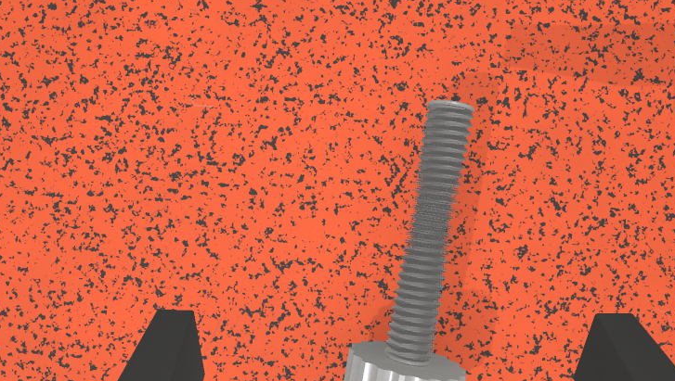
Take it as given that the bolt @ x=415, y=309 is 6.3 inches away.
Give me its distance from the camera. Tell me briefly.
6.3 inches from the camera.
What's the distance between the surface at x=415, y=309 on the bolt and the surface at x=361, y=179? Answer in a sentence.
I get 1.9 inches.
